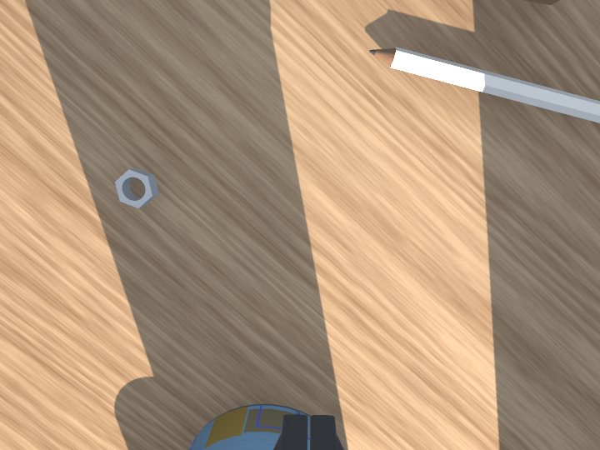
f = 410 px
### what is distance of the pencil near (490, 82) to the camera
14.1 cm

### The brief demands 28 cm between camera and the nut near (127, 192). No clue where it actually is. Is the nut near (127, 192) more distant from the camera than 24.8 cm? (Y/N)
N

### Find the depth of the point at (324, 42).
14.7 cm

